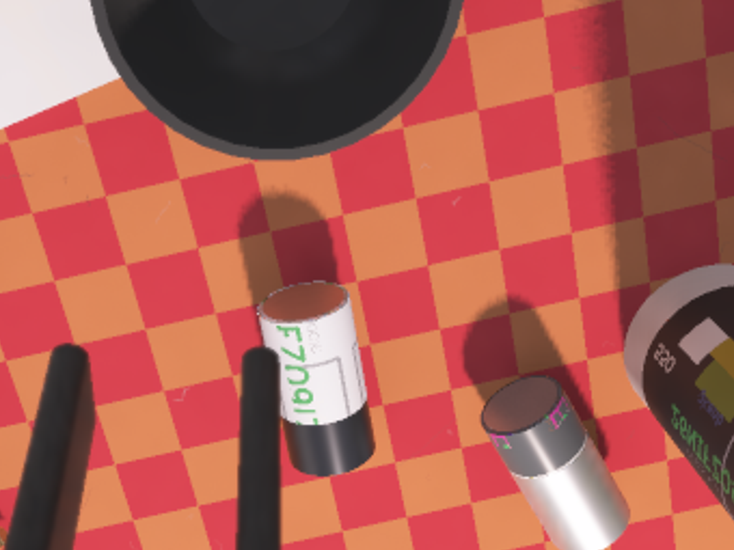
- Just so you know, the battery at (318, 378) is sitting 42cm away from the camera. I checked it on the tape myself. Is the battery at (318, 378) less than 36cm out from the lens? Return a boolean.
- false
